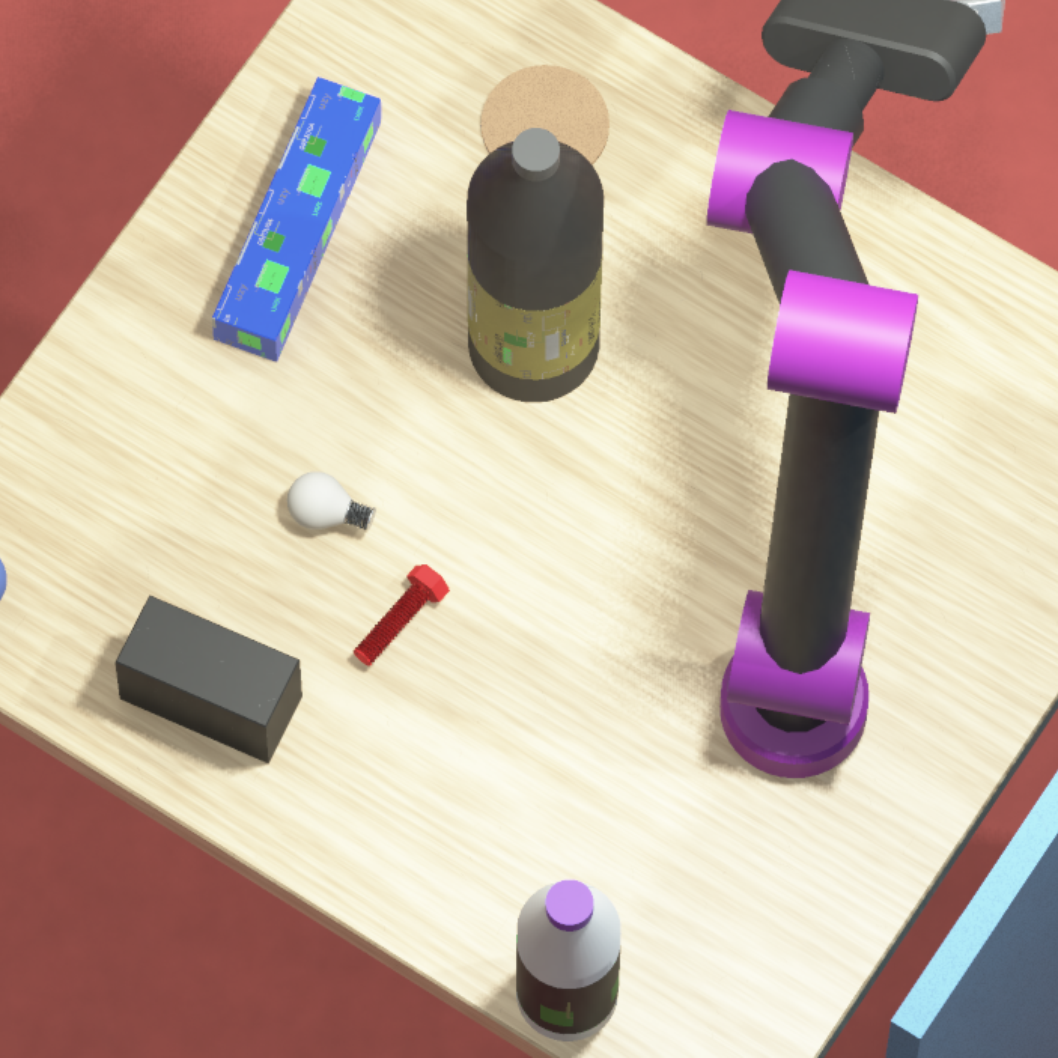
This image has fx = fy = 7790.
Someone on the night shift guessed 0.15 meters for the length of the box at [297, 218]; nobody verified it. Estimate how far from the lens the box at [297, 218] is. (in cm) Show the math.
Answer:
True span ≈ 19.6 cm
Endpoints: (241, 347), (353, 89)
Apparent span = √((353 − 241)² + (347 − 89)²) = 281 px
Depth = focal length × true span ÷ apparent span = 7790 × 19.6 ÷ 281 = 543.4 cm
